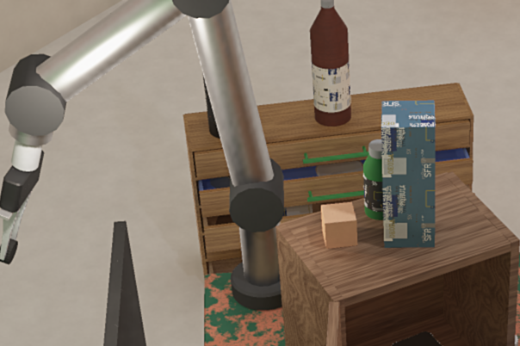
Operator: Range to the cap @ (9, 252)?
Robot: It's roughly 2.4 m from the lens.
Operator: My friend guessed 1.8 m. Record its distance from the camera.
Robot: Depth: 2.4 m.
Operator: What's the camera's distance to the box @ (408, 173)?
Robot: About 2 m from the camera.
